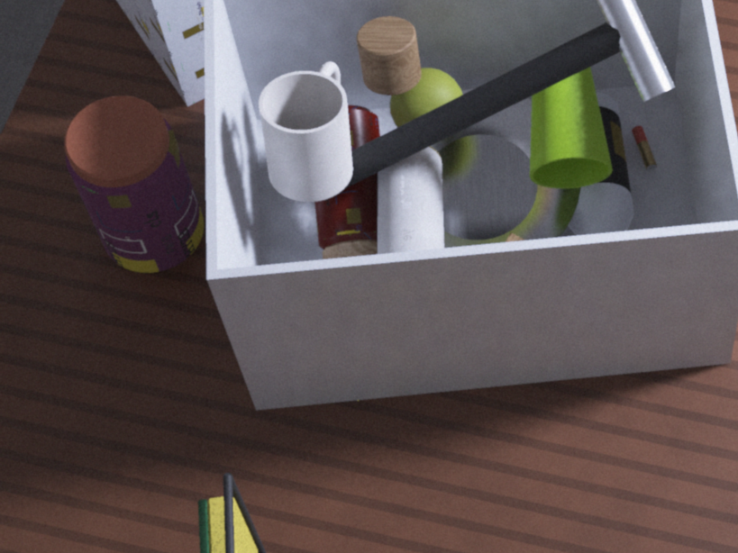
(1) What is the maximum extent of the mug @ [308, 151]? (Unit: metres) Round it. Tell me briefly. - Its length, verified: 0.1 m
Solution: From what you told me, 0.1 m.
